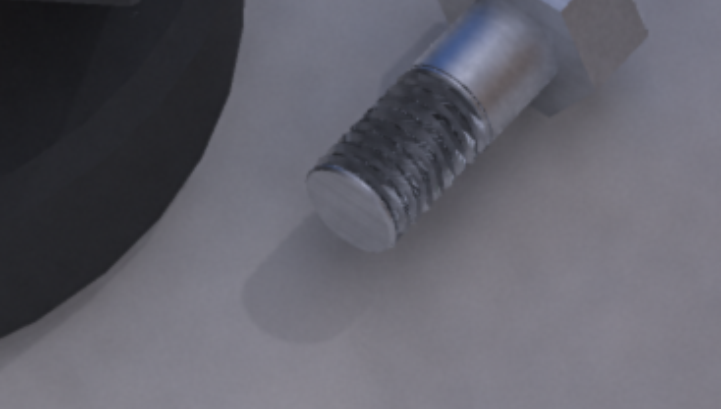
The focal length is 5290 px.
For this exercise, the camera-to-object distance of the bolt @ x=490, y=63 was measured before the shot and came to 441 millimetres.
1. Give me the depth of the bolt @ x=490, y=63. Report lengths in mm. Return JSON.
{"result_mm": 441}
